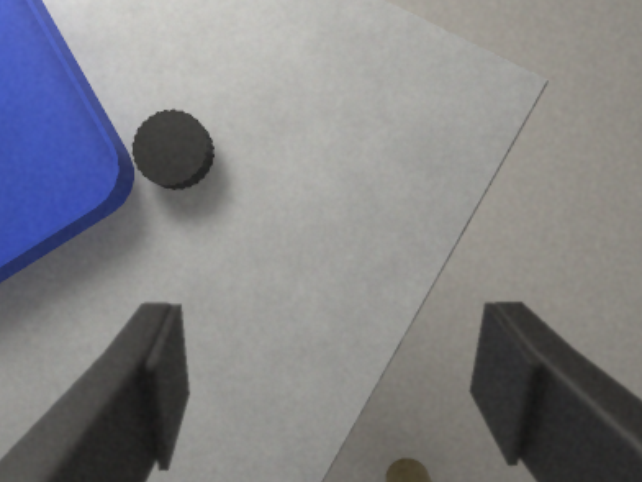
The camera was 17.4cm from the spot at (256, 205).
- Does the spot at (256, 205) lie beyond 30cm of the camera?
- No
